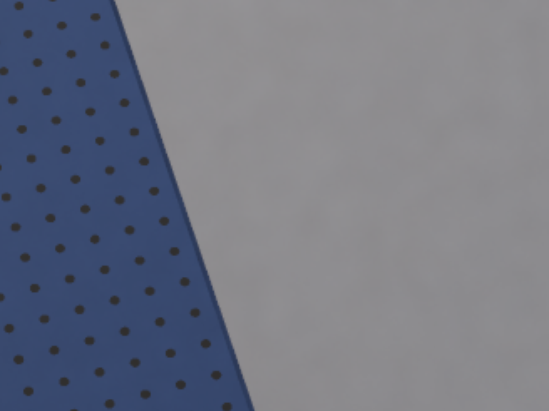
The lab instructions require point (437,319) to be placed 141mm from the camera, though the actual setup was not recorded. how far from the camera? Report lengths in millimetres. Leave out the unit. 1944
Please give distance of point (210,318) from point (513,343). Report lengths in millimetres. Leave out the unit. 876
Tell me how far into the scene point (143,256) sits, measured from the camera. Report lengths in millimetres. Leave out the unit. 1087
